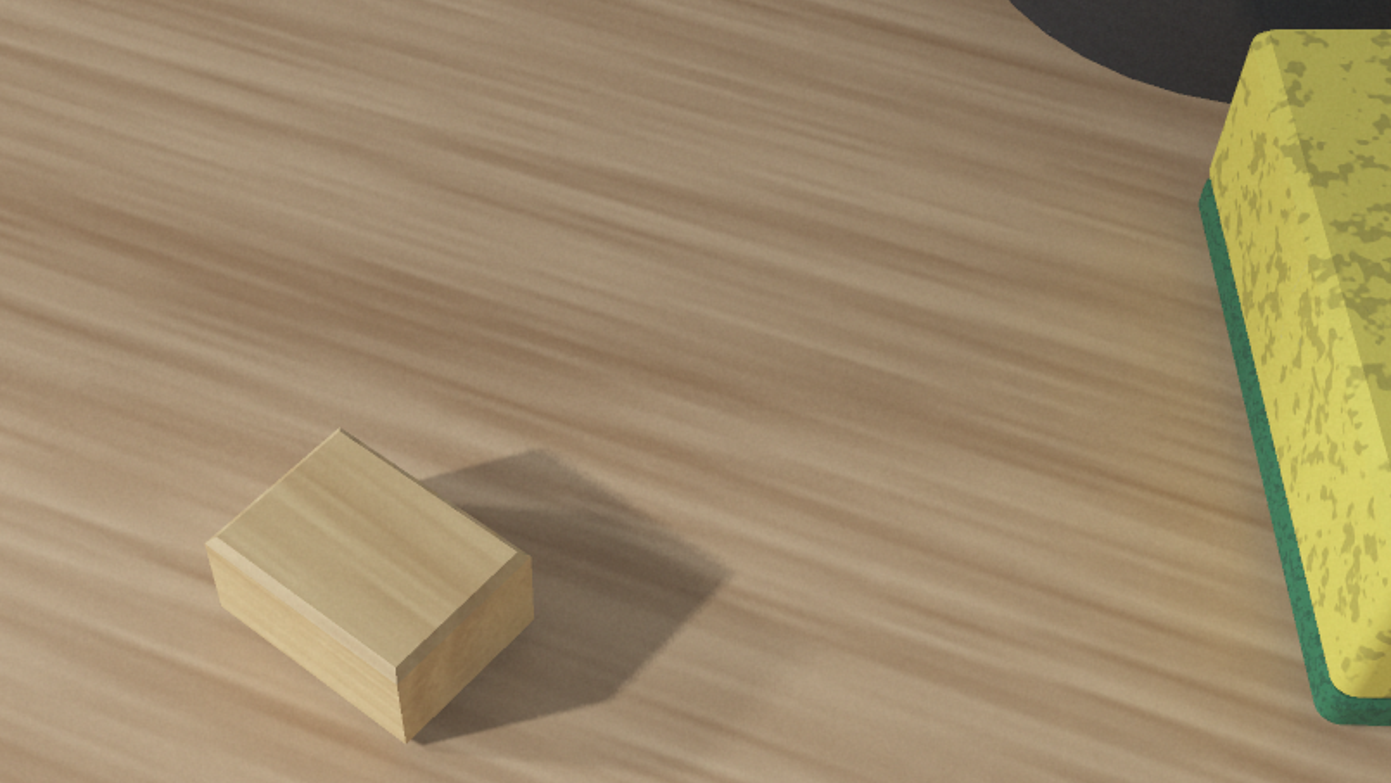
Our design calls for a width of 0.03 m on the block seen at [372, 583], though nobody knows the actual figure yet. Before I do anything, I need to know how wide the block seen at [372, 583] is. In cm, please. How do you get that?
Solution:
Distance from the camera ≈ 27.2 cm
Endpoints: (262, 495), (486, 663)
Span in the image = √((486 − 262)² + (663 − 495)²) = 280 px
Focal length ≈ 2000 px
Physical span = distance from the camera × span in the image ÷ focal length = 27.2 × 280 ÷ 2000 = 3.8 cm
